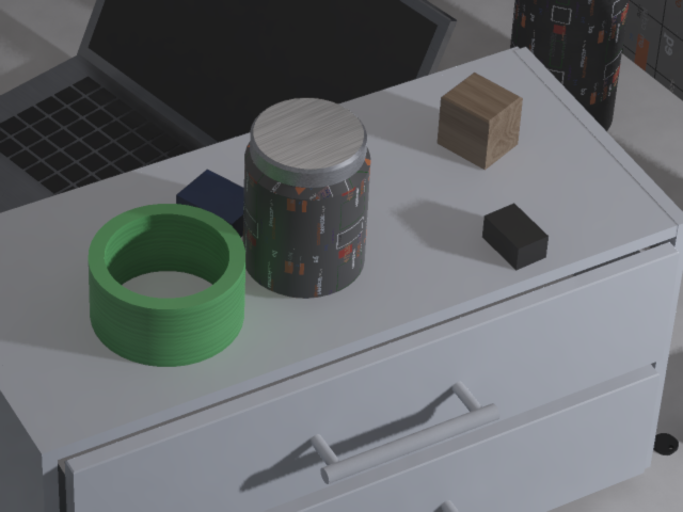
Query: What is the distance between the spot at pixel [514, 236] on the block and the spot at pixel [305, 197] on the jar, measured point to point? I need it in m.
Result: 0.16 m
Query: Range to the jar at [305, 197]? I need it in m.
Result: 1.68 m
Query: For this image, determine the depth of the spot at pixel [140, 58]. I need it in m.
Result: 2.22 m
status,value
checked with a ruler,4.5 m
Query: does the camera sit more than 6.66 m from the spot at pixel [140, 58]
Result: no
